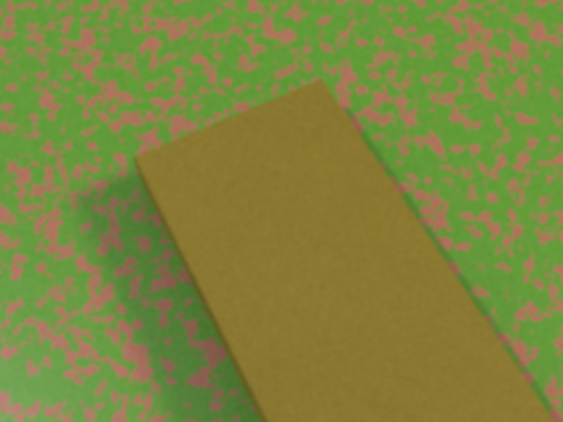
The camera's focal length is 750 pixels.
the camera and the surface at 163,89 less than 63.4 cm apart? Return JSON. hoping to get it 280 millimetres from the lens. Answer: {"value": true}
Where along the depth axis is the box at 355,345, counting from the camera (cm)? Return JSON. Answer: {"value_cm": 31.4}
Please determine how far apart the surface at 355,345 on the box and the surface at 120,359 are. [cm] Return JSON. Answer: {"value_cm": 10.7}
